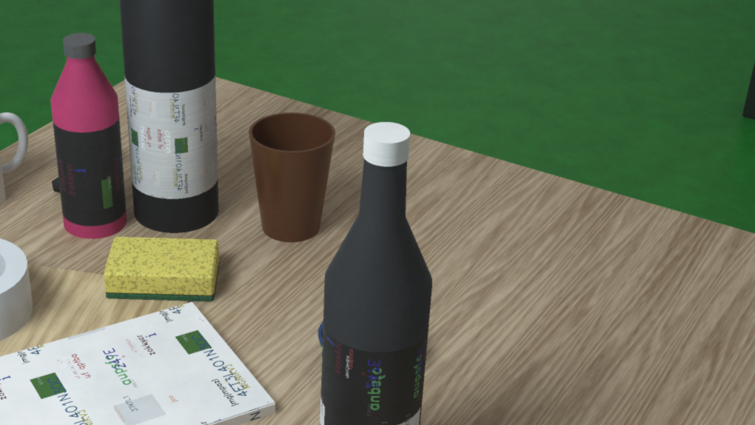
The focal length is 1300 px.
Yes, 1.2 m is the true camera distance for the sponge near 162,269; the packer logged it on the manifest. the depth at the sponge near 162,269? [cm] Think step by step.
Depth ~ 120.0 cm (given)
There's nothing to calculate: the depth is 120.0 cm.
